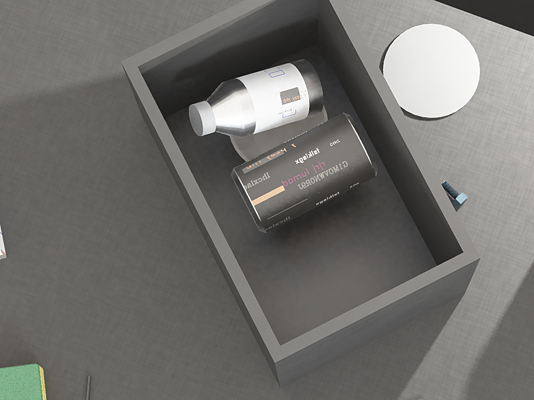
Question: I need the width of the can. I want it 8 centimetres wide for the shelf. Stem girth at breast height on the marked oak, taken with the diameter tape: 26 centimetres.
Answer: About 7 centimetres

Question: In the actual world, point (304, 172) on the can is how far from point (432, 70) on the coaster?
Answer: About 24 centimetres

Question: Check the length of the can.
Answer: About 12 centimetres

